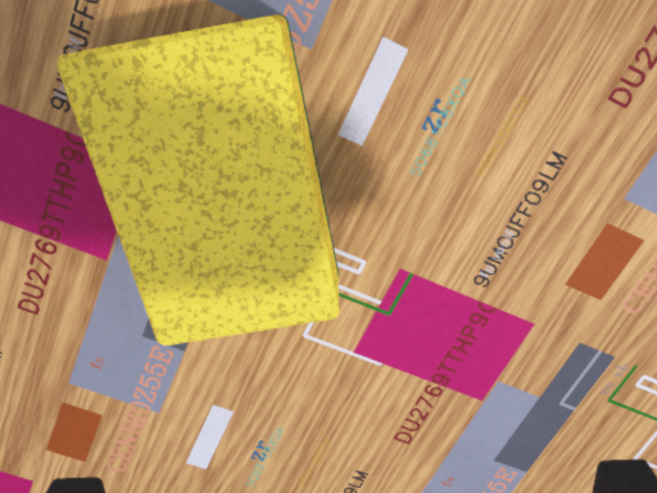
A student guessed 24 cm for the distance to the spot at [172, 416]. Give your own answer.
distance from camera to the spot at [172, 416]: 25.7 cm
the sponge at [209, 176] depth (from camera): 17.2 cm
